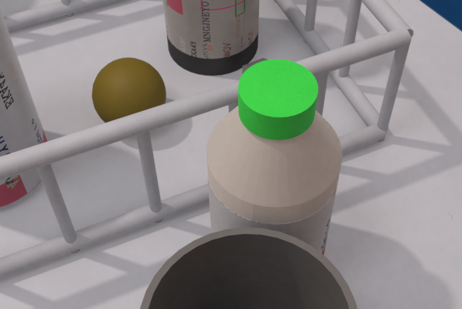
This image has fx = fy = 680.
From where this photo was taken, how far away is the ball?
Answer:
37.2 cm.
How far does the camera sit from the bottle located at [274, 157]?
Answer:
25.9 cm.
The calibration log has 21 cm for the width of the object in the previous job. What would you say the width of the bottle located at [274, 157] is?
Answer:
5.6 cm.
